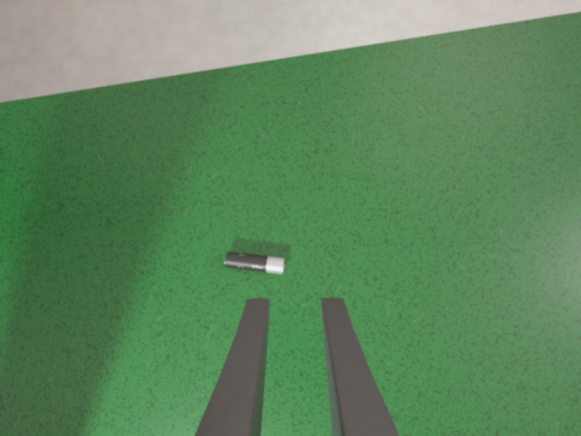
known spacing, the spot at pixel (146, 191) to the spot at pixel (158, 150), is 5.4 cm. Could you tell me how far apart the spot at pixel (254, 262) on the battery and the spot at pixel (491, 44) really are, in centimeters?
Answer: 41.5 cm
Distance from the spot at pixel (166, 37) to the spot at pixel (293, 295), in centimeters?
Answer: 115.1 cm
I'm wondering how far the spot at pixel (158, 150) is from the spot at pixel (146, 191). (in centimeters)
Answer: 5.4 cm
